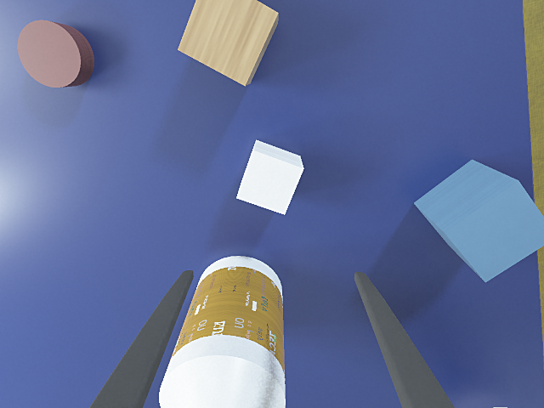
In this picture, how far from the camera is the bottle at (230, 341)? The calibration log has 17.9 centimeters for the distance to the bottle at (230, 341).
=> 17.9 centimeters from the camera.
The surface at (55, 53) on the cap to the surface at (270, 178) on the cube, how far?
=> 14.4 centimeters
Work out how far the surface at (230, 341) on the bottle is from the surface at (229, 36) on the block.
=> I get 15.8 centimeters.
